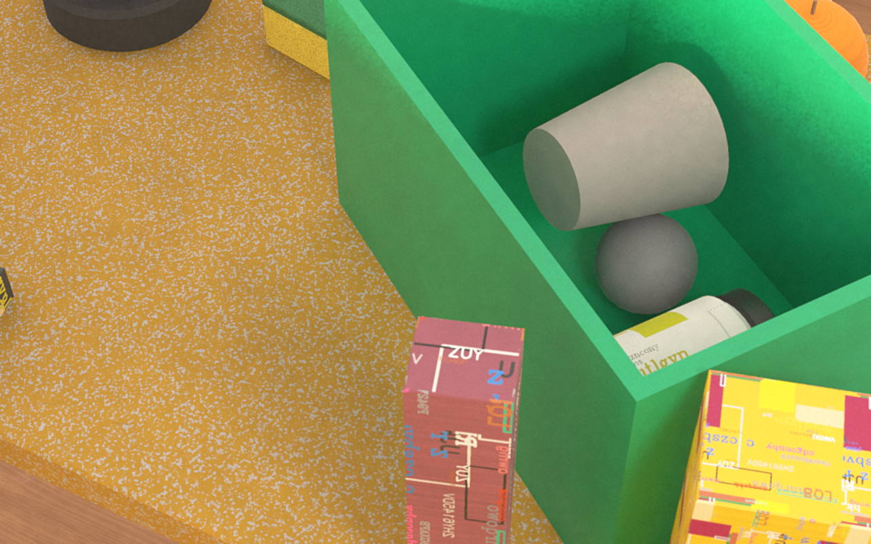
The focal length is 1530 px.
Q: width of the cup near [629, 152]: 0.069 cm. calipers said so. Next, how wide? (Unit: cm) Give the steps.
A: 0.069 cm can't be right, so I'll go by the picture.
Depth ≈ 80.8 cm
Edge pixels: (596, 96), (655, 213)
Apparent size = √((655 − 596)² + (213 − 96)²) = 131 px
Physical size = depth × apparent size ÷ focal length = 80.8 × 131 ÷ 1530 = 6.9 cm
